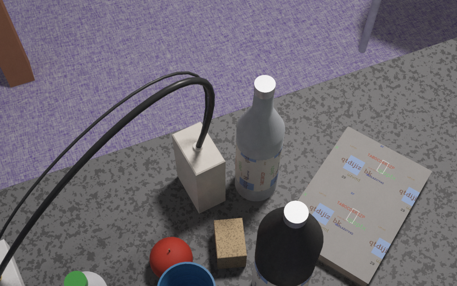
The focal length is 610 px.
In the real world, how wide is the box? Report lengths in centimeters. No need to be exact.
The box measures 5 centimeters across.

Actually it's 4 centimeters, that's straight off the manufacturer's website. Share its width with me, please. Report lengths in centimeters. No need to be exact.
The box measures 4 centimeters across.

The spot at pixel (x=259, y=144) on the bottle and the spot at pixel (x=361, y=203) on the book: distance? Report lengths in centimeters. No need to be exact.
Measured point to point, the spot at pixel (x=259, y=144) on the bottle and the spot at pixel (x=361, y=203) on the book are 20 centimeters apart.

